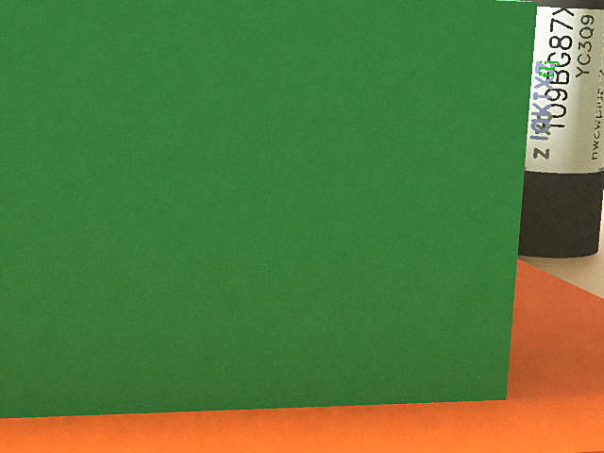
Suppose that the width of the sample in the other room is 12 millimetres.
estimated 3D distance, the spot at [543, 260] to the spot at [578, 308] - 99 millimetres
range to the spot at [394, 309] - 405 millimetres
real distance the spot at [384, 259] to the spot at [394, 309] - 16 millimetres
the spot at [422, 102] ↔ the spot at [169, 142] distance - 74 millimetres
